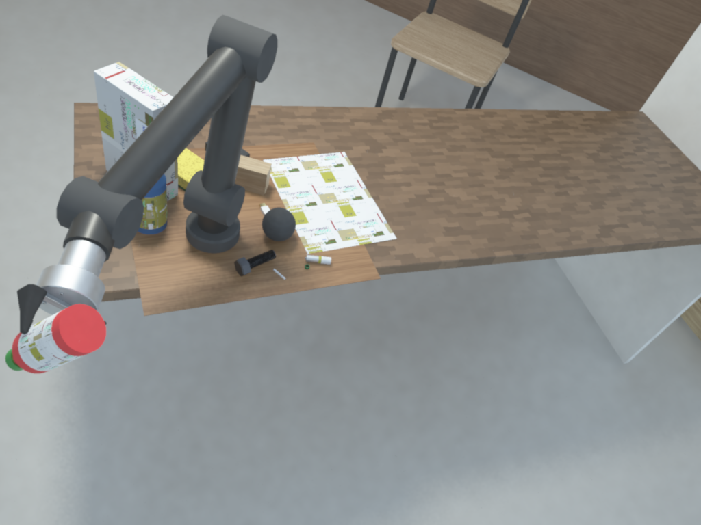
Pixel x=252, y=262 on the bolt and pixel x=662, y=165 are 1.314 m apart.
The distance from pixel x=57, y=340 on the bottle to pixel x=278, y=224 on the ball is 0.538 m.
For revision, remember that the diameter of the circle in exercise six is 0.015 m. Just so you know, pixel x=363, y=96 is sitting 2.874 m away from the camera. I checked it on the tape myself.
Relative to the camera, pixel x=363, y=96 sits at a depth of 2.874 m.
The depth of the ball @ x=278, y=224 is 1.11 m.
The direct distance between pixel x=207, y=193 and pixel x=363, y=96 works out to 2.014 m.
